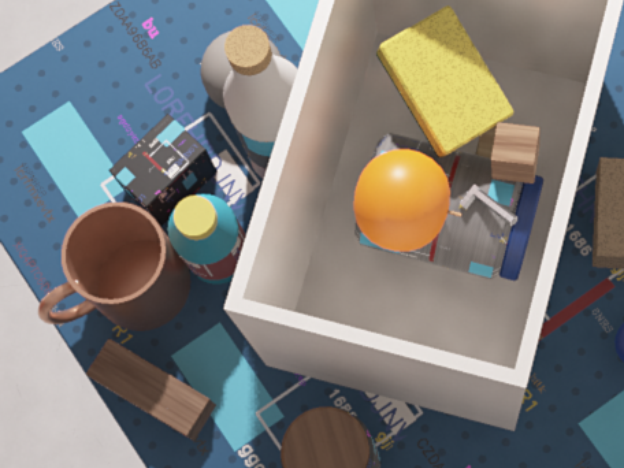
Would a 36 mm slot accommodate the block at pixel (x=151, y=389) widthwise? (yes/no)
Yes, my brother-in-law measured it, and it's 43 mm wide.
no
